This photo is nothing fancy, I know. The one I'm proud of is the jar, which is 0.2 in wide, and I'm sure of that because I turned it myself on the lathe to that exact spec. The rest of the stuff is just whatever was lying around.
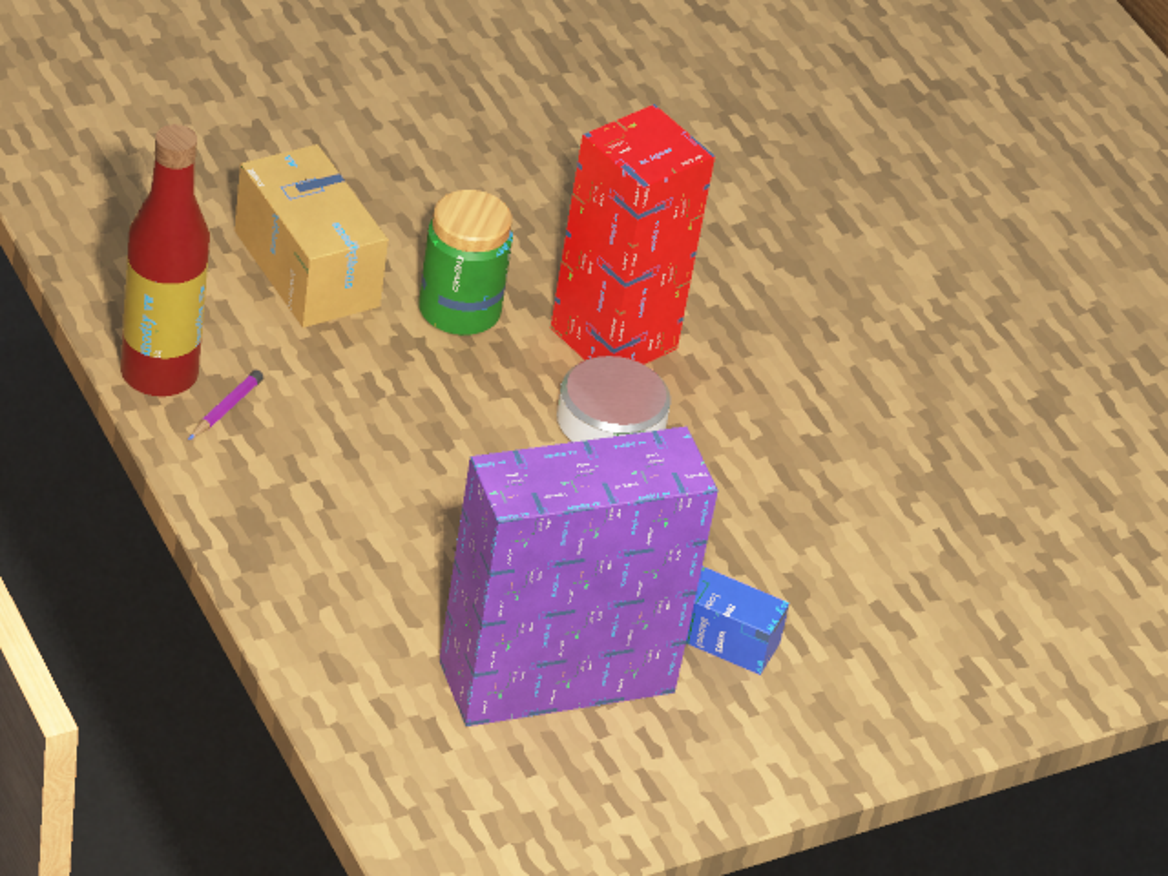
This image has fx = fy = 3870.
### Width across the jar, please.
About 0.2 ft, going by the photo. Is 0.2 in a typo?

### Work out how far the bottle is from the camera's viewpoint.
9.4 ft.

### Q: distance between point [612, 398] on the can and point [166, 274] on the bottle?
1.2 ft.

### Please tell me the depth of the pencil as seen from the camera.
9.7 ft.

